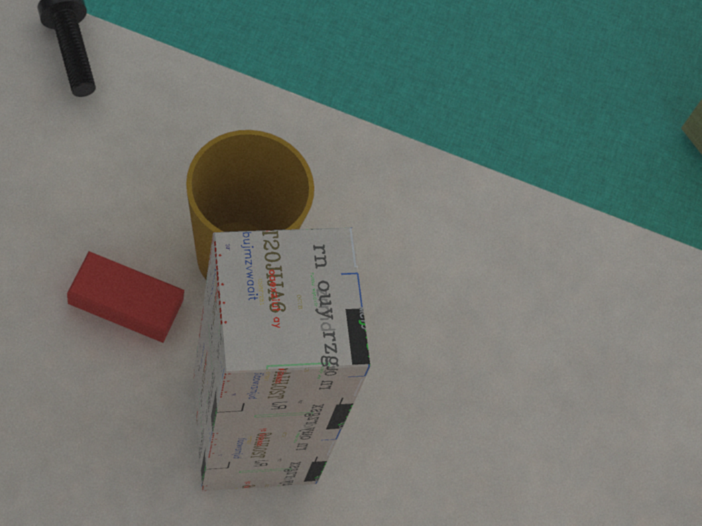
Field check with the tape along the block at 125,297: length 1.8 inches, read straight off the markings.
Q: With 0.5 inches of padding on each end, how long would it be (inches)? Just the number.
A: 2.8
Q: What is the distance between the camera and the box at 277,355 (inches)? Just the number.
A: 18
